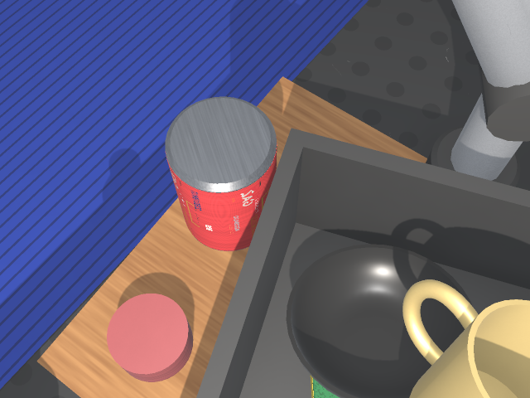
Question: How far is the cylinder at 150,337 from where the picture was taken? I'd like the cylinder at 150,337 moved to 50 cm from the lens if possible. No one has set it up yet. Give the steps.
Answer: Real span ≈ 6.2 cm
Endpoints: (120, 306), (181, 368)
Span in pixels = sqrt((181 - 120)^2 + (368 - 306)^2) = 87 px
Focal length ≈ 610 px
Distance from the camera = focal length * real span / span in pixels = 610 * 6.2 / 87 = 43.5 cm
